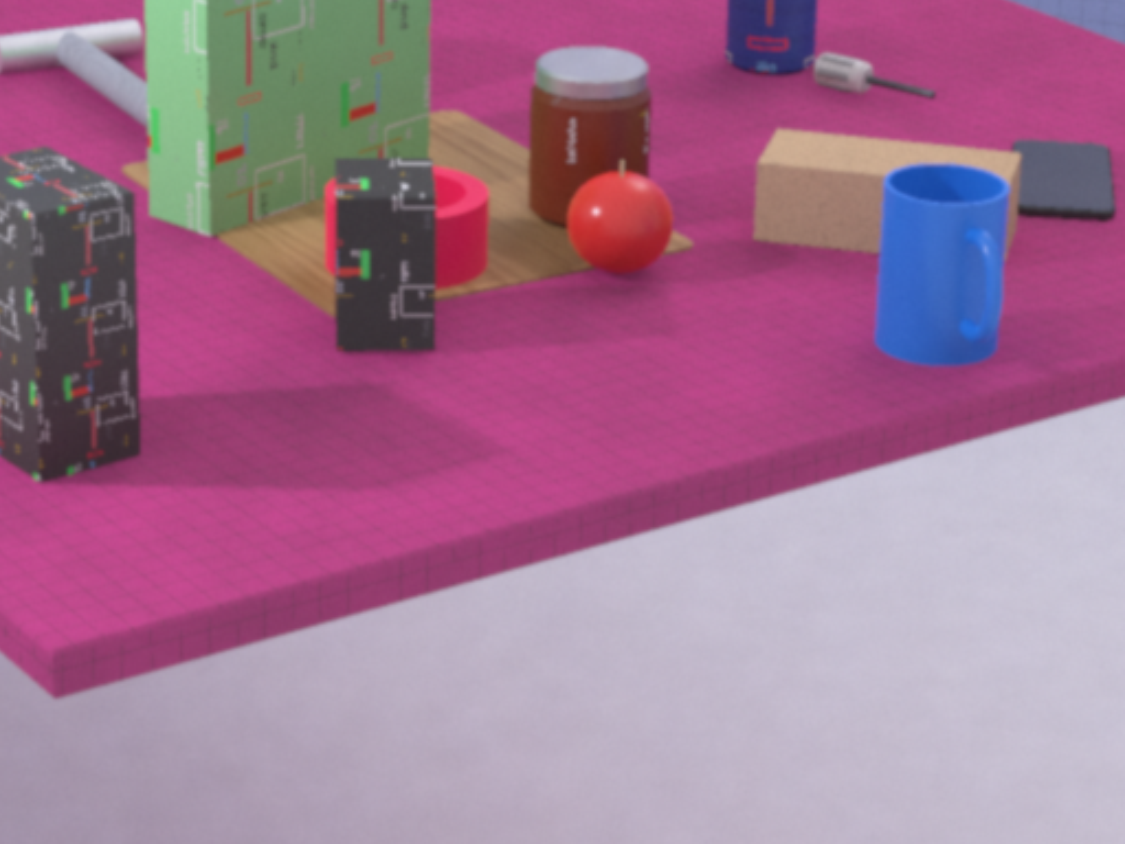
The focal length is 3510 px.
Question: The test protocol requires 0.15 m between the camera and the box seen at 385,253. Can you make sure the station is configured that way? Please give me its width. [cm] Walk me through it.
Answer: Distance ~ 207.8 cm
Endpoints: (335, 254), (433, 254)
Span in pixels = 433 - 335 = 98 px
Actual span = distance * span in pixels / focal length = 207.8 * 98 / 3510 = 5.8 cm
